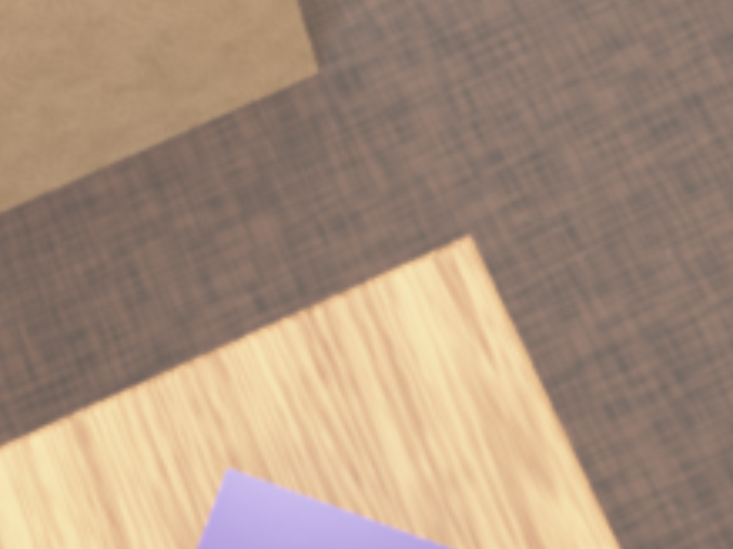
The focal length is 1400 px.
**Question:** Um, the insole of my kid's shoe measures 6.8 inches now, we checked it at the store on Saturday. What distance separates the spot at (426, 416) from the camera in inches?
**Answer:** 15.6

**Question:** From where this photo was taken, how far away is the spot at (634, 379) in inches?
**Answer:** 41.1

